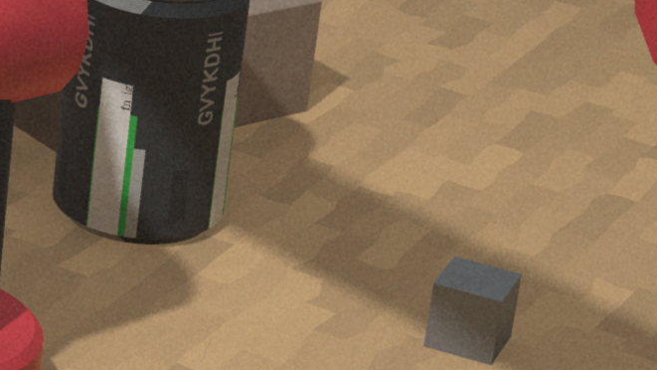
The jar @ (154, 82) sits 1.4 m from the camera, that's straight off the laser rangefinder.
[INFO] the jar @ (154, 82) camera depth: 1.4 m
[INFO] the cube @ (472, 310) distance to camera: 1.37 m
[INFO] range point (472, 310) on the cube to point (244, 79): 0.27 m
